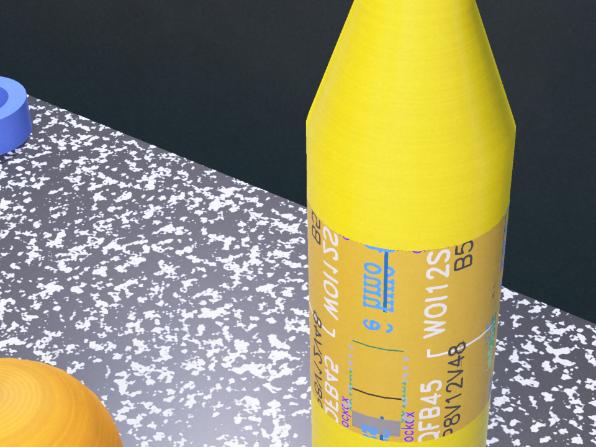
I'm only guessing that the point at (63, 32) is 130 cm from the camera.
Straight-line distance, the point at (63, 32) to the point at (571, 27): 49.6 cm.
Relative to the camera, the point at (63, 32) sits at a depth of 111.4 cm.
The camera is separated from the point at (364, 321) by 37 cm.
